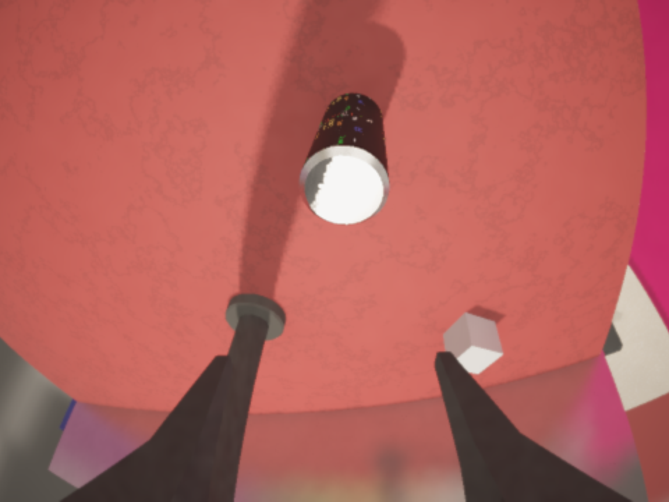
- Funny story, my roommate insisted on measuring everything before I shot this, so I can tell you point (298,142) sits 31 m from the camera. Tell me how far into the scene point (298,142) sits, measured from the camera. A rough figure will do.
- That 31 m doesn't fit this picture. I'd estimate 31 cm.
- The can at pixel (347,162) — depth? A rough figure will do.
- roughly 18 cm
